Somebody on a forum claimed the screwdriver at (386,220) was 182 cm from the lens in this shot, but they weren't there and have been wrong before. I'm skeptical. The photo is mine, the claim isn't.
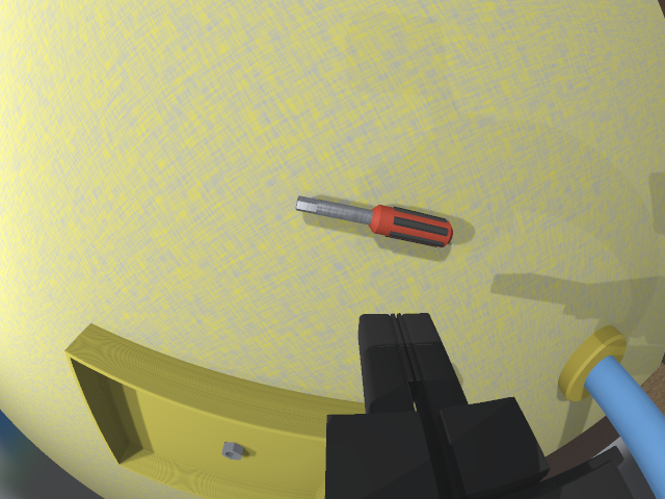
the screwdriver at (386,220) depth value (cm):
14
